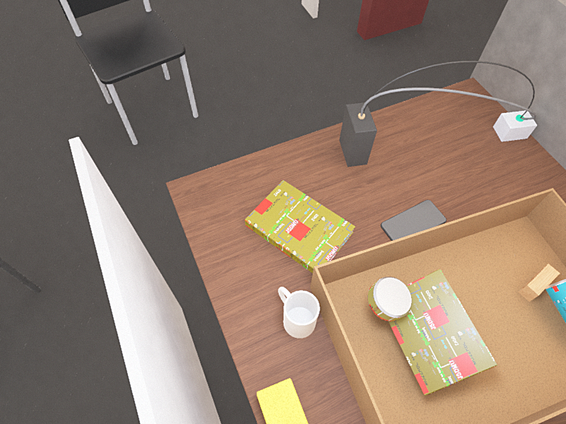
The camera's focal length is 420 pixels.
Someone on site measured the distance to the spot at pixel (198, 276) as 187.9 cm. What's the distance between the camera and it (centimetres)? 187.9 cm
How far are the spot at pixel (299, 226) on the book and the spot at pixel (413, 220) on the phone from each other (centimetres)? roughly 28.1 cm
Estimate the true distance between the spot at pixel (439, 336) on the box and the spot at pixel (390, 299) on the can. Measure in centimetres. roughly 11.6 cm
